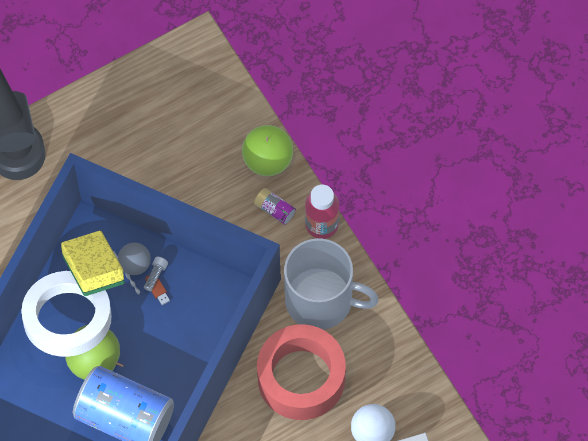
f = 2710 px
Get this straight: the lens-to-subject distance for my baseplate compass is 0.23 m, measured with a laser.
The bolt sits 3.54 m from the camera.
